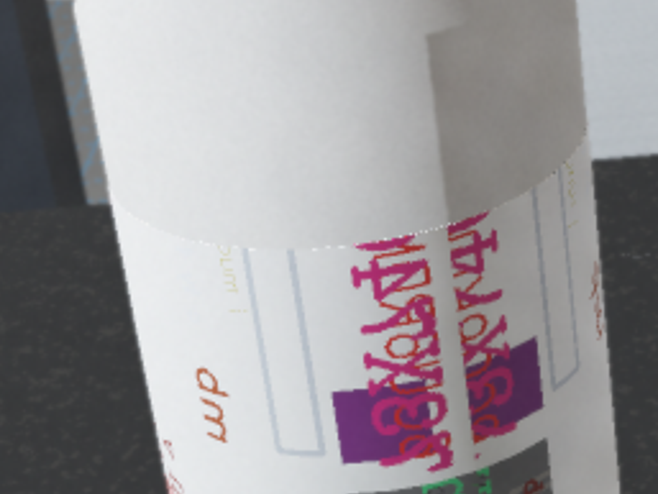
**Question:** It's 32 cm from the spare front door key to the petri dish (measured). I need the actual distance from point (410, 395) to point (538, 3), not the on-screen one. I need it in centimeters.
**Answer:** 4.7 centimeters

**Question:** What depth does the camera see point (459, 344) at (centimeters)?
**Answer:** 21.9 centimeters

